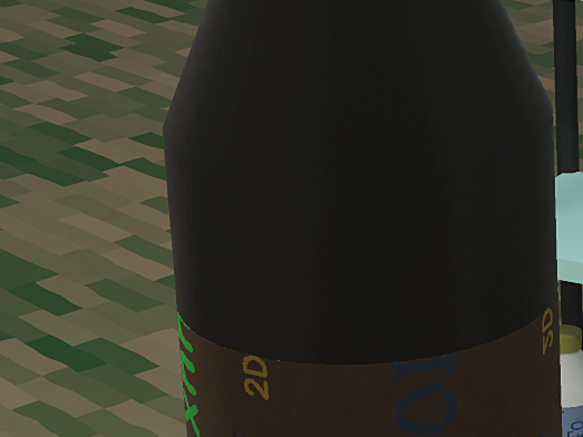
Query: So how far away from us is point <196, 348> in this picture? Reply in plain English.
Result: The camera depth at point <196, 348> is 19.8 in.
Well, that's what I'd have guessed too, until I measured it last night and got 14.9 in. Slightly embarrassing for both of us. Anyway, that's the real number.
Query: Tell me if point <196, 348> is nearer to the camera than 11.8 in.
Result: nope
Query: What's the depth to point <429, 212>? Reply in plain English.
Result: The camera depth at point <429, 212> is 14.1 in.
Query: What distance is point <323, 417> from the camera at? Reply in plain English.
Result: The distance from the camera to point <323, 417> is 14.4 in.
